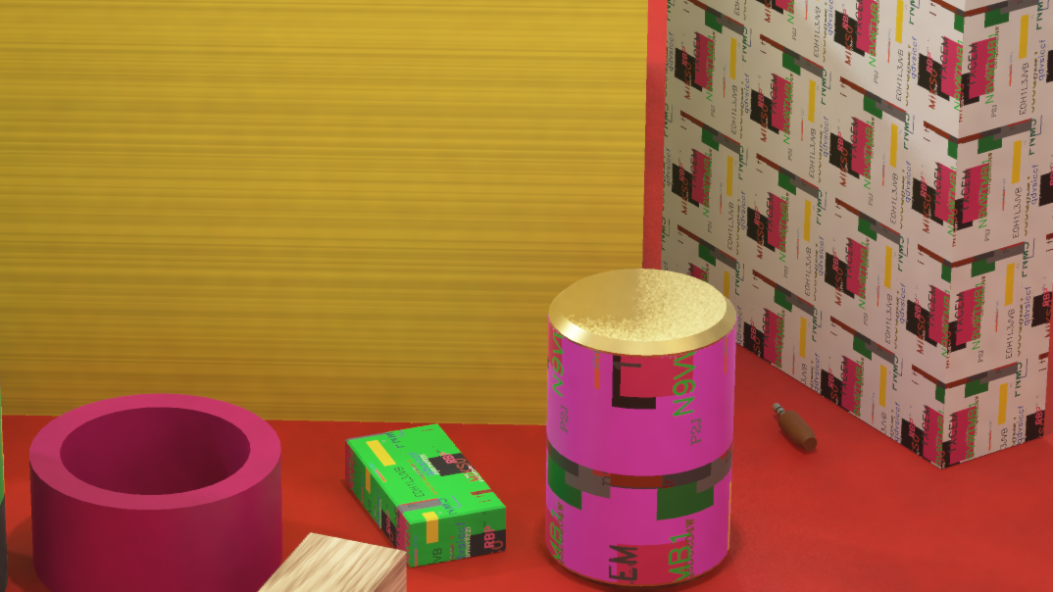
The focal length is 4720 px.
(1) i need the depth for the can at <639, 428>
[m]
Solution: 1.84
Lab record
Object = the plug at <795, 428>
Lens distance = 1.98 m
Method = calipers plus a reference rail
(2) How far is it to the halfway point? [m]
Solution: 0.99
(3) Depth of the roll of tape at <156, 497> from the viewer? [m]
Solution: 1.84
